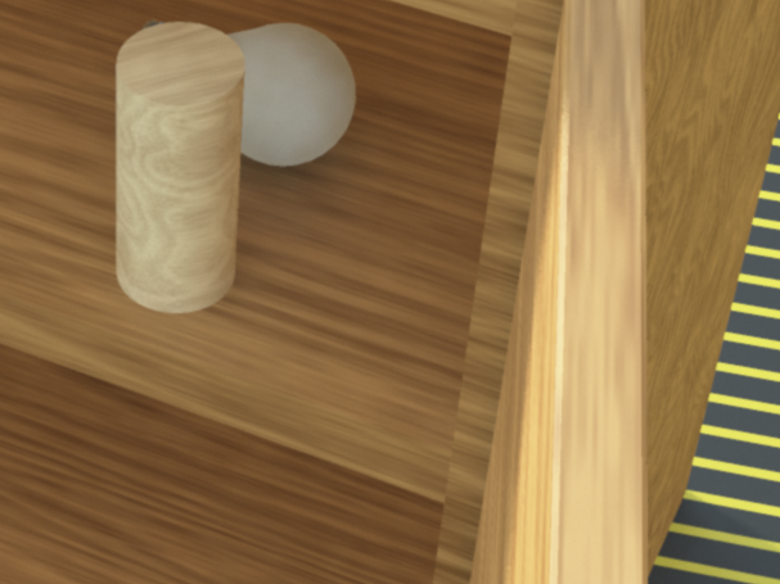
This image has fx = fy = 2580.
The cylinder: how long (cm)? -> 6.9 centimeters
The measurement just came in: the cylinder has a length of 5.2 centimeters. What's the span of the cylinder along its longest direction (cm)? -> 5.2 centimeters
